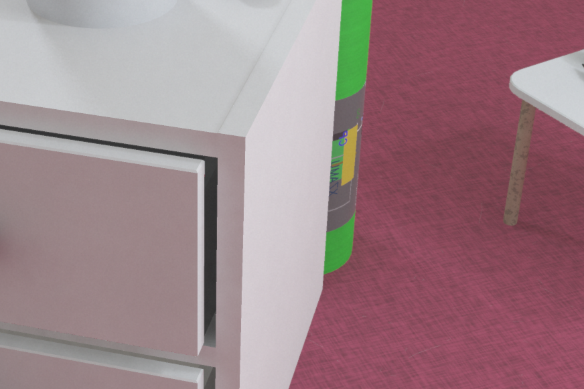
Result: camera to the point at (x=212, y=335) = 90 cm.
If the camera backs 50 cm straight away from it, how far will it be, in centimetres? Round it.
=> 140 cm
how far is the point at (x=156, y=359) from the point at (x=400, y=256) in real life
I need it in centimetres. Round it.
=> 31 cm
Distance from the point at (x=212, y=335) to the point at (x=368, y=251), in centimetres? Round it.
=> 45 cm
